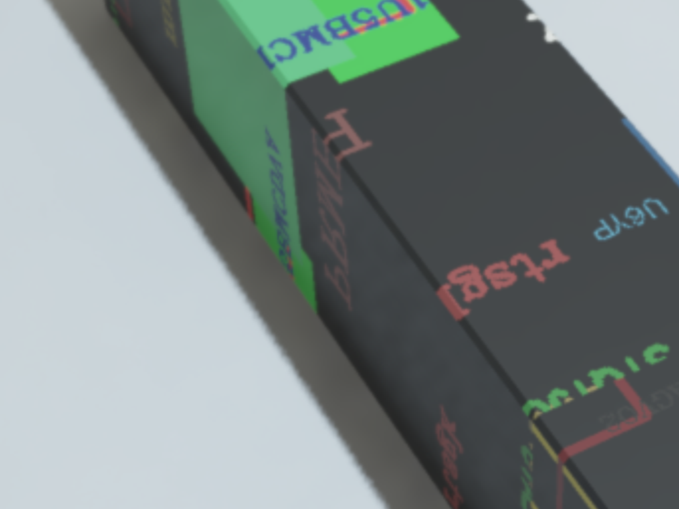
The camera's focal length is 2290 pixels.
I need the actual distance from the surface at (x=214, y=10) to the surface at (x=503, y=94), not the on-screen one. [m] 0.047
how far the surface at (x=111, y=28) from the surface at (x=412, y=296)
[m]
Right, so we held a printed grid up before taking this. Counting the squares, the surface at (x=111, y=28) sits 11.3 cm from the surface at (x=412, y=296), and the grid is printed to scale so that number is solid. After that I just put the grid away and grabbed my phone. 0.113
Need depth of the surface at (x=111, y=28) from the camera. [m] 0.385
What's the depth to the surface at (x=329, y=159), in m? 0.303
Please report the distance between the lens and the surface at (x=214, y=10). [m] 0.327
